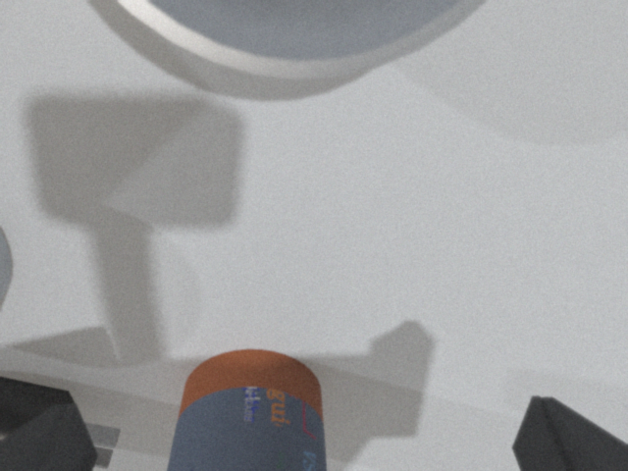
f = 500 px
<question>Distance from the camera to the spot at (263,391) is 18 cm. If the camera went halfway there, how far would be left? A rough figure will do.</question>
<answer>9 cm</answer>
